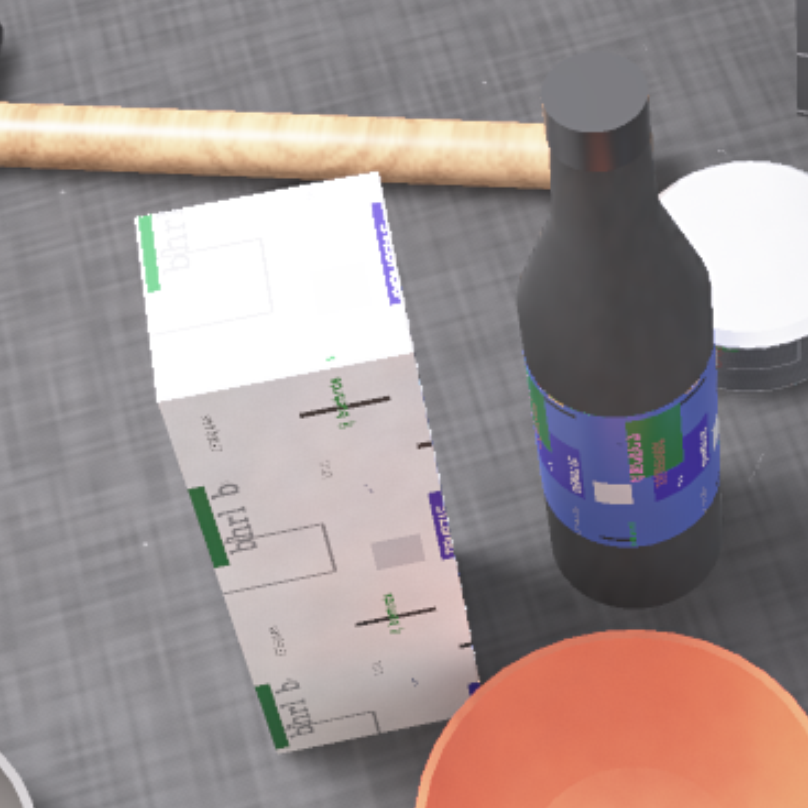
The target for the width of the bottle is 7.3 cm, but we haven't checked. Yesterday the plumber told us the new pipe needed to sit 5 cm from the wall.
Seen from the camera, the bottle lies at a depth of 80.8 cm.
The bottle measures 5.7 cm across.
